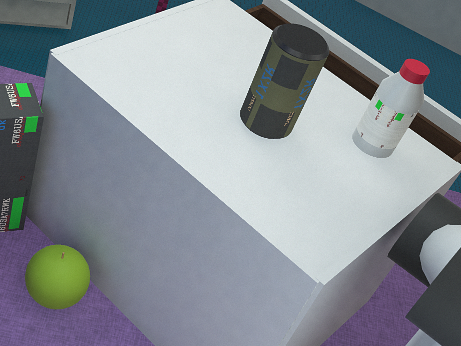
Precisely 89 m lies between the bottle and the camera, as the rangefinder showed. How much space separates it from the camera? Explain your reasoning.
89 m can't be right, so I'll go by the picture.
Real size ≈ 12.3 cm
Opposite edges: (366, 152), (420, 61)
Size in the image = √((420 - 366)² + (152 - 61)²) = 106 px
Focal length ≈ 760 px
Depth = focal length × real size / size in the image = 760 × 12.3 / 106 = 88.2 cm
